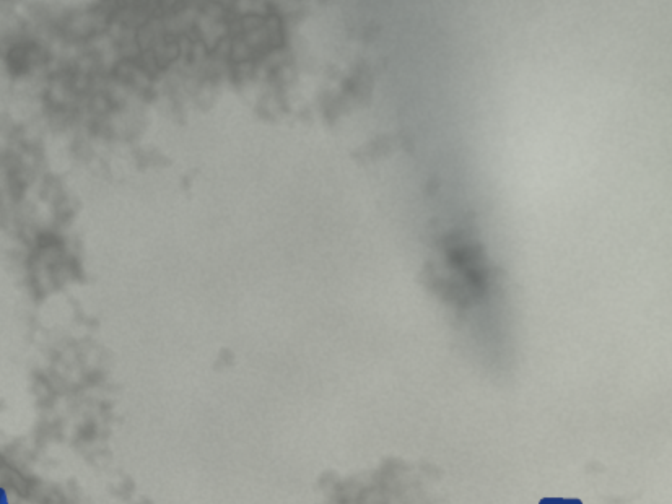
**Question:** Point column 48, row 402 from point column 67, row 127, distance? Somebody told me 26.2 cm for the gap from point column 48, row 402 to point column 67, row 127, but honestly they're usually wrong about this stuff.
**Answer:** 5.5 cm

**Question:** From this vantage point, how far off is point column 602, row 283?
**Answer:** Maybe 12.1 cm.

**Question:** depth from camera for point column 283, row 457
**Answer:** Approximately 13.8 cm.

